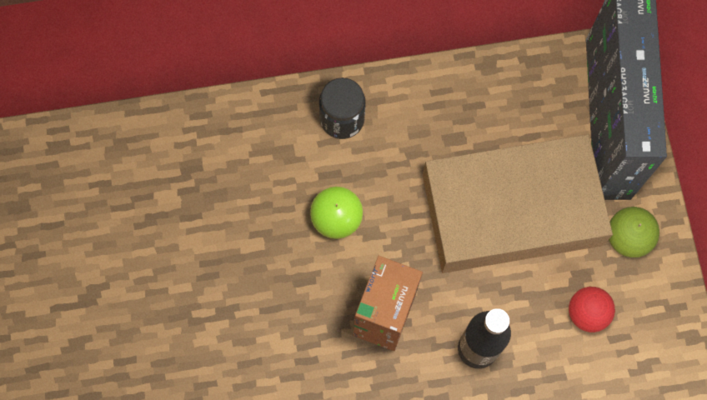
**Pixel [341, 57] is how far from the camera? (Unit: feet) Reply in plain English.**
Pixel [341, 57] has a depth from the camera of 9.8 ft.

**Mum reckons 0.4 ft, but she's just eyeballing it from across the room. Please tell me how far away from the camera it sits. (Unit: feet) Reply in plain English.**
The range from the camera to pixel [341, 57] is 9.8 ft.

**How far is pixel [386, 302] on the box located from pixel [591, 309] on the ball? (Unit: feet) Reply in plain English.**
The 3D distance between pixel [386, 302] on the box and pixel [591, 309] on the ball comes to 1 ft.

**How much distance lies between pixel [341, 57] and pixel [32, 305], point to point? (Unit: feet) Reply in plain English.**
Straight-line distance, pixel [341, 57] to pixel [32, 305]: 4.3 ft.

